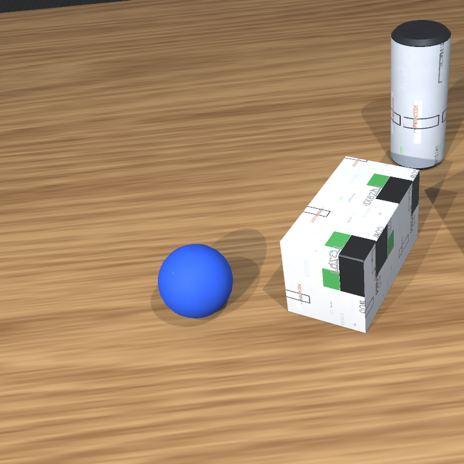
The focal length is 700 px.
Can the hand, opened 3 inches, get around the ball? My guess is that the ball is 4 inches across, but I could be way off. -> yep
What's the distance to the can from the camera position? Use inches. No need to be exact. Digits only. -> 25
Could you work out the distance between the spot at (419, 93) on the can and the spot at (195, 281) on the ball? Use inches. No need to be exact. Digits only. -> 11
